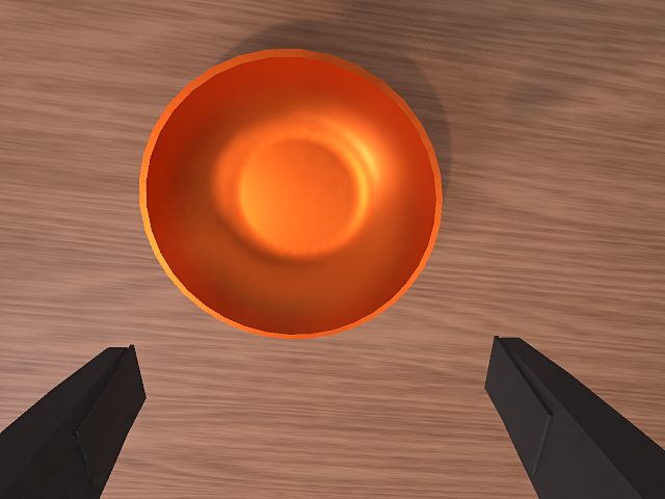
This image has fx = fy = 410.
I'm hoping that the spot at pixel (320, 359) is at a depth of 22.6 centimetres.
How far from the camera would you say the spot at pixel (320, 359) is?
27.1 centimetres
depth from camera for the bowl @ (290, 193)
22.1 centimetres
